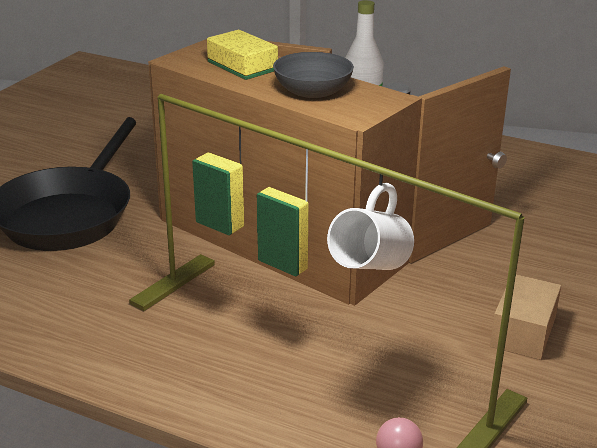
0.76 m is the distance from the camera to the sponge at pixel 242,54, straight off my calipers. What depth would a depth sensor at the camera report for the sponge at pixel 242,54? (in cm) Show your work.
Distance from the camera = 76.0 cm (from the question)
Answer: 76.0 cm
